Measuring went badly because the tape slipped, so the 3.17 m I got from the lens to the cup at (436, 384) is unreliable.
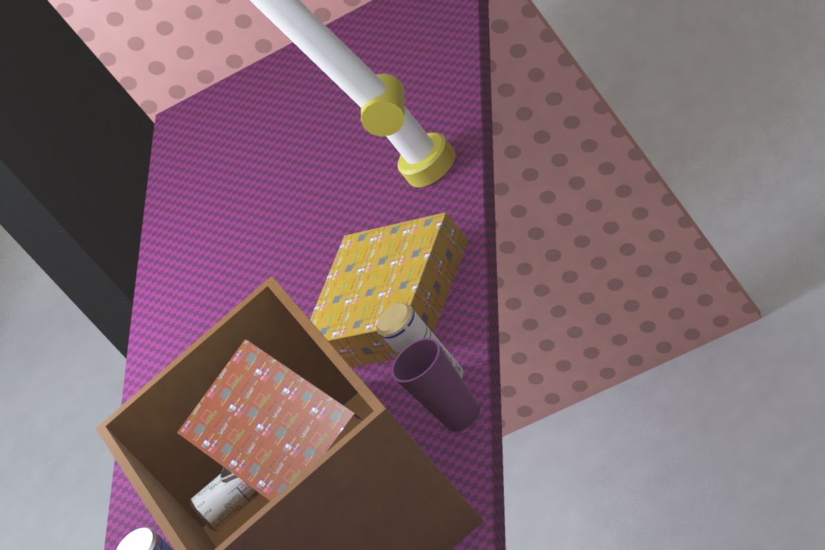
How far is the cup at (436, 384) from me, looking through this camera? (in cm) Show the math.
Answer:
Real size ~ 12.7 cm
Edge pixels: (404, 348), (475, 419)
Size in pixels = sqrt((475 - 404)**2 + (419 - 348)**2) = 100 px
Focal length ~ 2860 px
Distance = focal length * real size / size in pixels = 2860 * 12.7 / 100 = 363.2 cm
